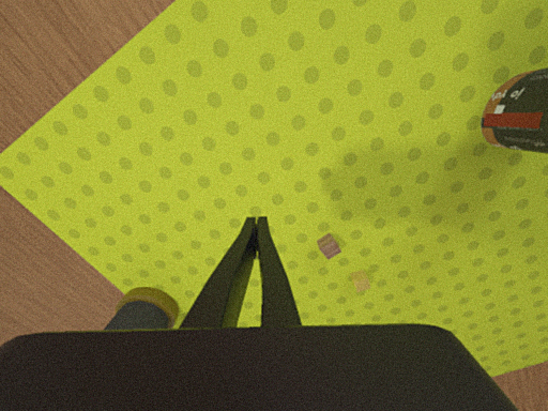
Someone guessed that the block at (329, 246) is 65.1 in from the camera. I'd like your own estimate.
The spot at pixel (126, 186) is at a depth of 10.4 in.
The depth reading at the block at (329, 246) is 10.7 in.
